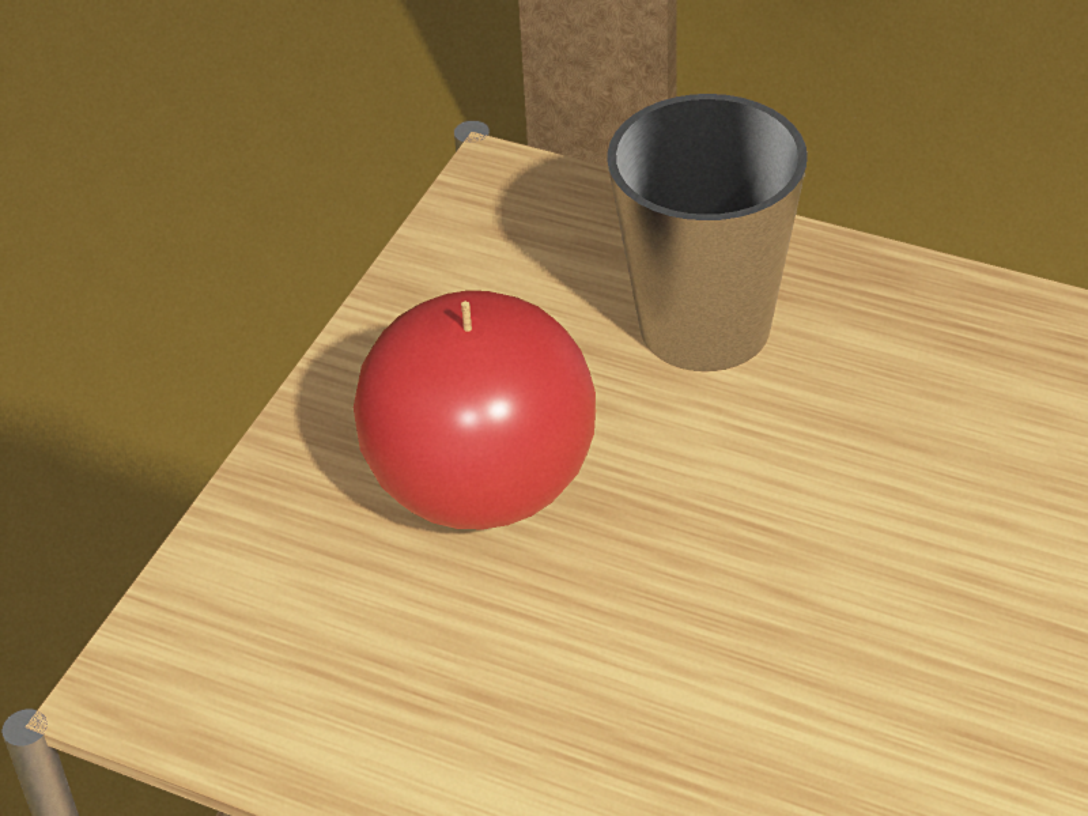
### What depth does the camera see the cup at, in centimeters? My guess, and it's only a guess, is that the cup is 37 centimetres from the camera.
Looks like 72.4 centimetres.

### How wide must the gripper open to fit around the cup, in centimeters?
I'd say 5.8 centimetres.

